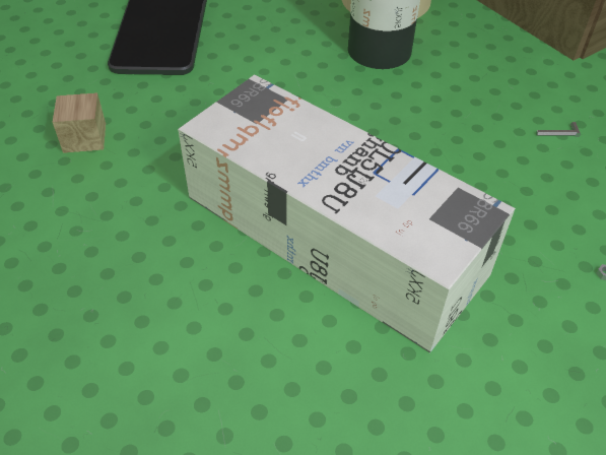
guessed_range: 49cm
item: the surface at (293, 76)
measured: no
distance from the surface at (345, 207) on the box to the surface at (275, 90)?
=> Just about 12.2cm.
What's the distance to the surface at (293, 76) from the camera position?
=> Somewhere near 60.9cm.
